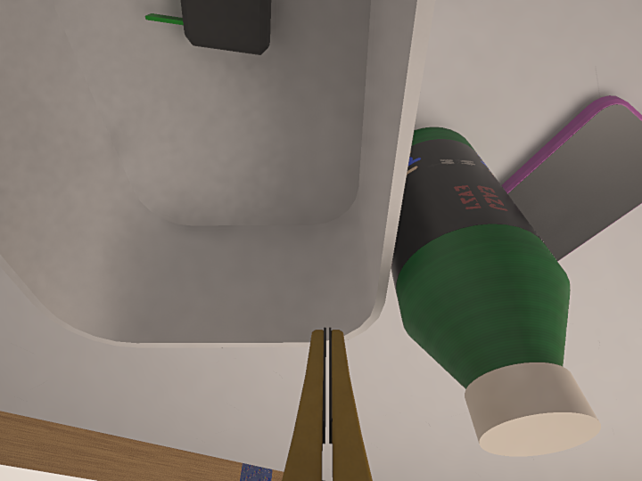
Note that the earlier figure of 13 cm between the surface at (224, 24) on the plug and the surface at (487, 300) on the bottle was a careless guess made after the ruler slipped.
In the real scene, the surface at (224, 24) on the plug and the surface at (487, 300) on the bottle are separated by 13.7 cm, point to point.
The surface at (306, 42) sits 15.1 cm from the camera.
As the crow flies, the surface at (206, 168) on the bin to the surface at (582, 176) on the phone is 20.7 cm.
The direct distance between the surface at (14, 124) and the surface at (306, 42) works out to 11.7 cm.
